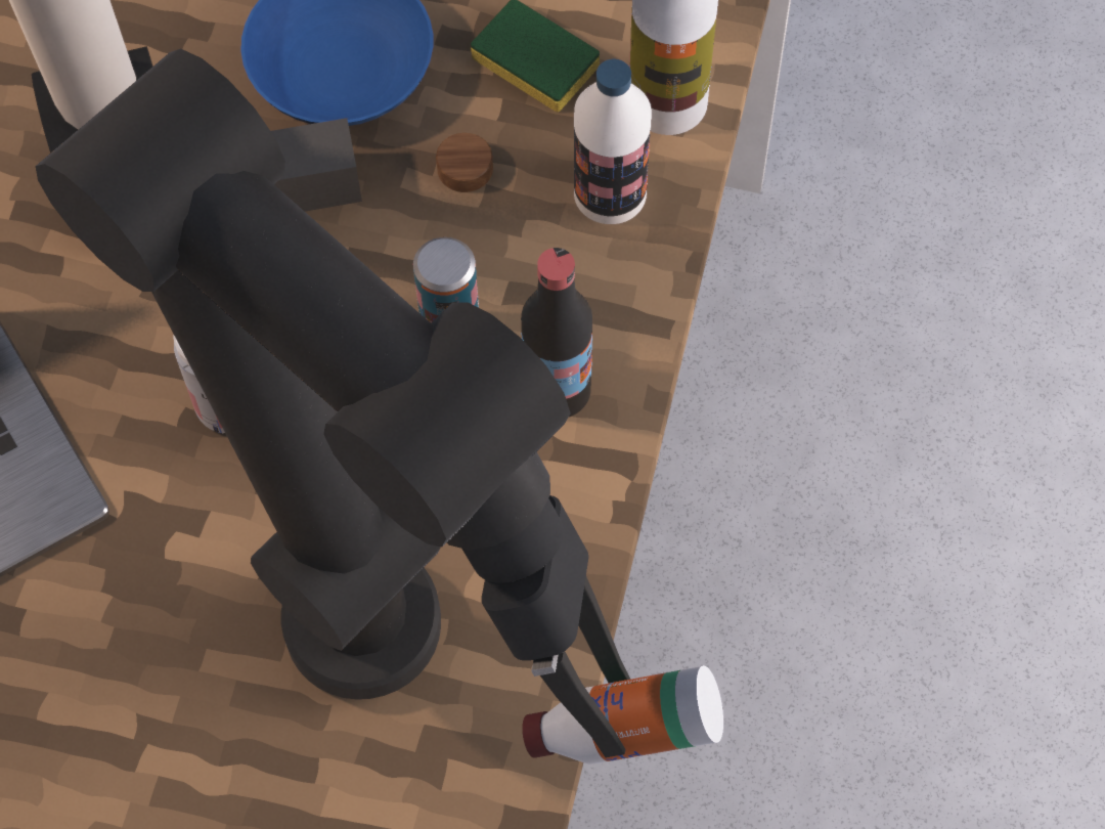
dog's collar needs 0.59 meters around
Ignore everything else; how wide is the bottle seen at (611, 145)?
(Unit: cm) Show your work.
Distance ≈ 196.9 cm
Edges: (574, 141), (649, 141)
Apparent size = 649 - 574 = 75 px
Focal length ≈ 2230 px
Real size = distance × apparent size / focal length = 196.9 × 75 / 2230 = 6.6 cm
